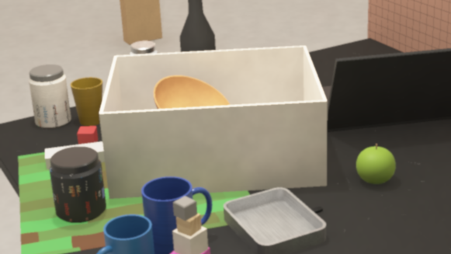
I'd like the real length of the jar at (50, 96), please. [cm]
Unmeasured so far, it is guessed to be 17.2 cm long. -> 13.9 cm
